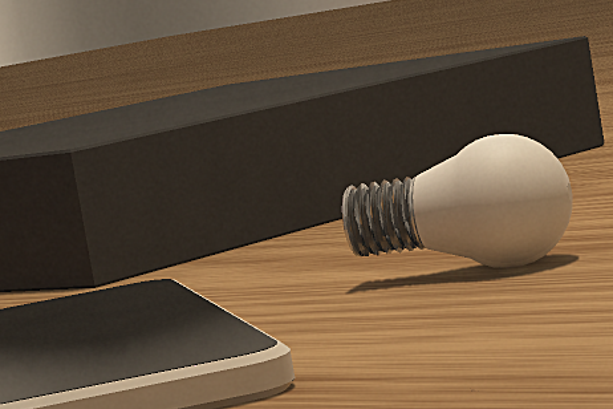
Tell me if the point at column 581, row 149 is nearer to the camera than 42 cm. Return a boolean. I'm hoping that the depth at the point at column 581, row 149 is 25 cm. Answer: false
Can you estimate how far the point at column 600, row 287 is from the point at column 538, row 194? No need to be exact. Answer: 4 cm
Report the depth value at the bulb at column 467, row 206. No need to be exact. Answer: 50 cm
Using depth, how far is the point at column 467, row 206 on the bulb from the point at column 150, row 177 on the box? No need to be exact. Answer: 15 cm
